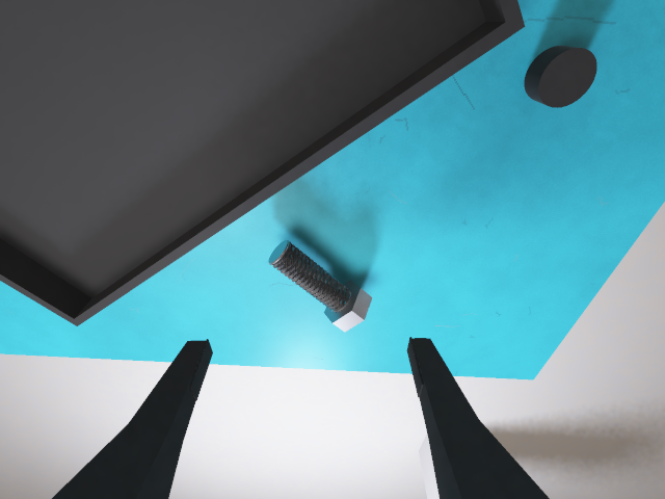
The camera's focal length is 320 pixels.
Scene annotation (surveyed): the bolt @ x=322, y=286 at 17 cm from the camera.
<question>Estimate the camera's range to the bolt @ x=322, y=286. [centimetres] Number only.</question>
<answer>17</answer>
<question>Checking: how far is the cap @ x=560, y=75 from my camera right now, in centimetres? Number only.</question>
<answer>11.8</answer>
